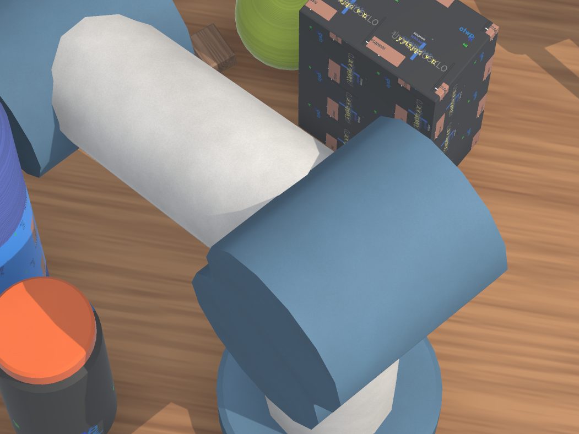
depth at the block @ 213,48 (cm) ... 148.1
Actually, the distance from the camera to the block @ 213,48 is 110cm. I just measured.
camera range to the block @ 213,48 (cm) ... 110
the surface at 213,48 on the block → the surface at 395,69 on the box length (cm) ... 15.3
